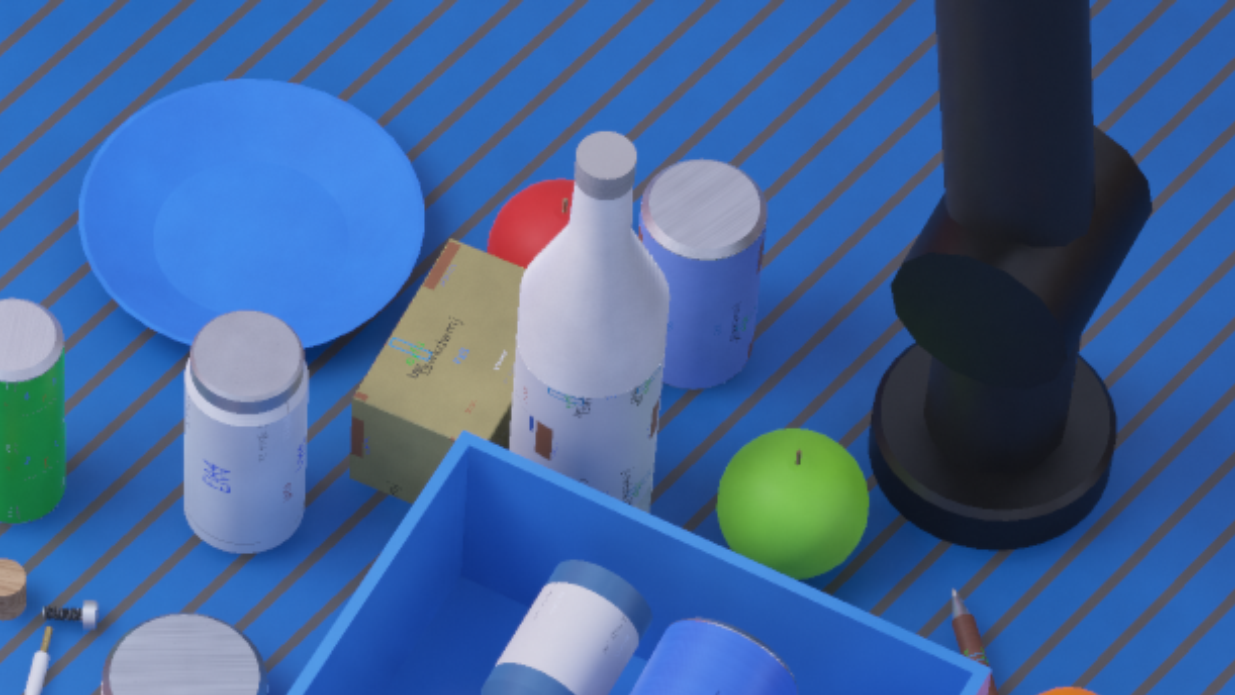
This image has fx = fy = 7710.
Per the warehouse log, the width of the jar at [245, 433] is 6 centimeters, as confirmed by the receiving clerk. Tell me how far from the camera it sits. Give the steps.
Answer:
Actual span = 6.0 cm (as stated)
Edges: (184, 431), (306, 431)
Apparent span = 306 - 184 = 122 px
Depth = focal length * actual span / apparent span = 7710 * 6.0 / 122 = 379.2 cm
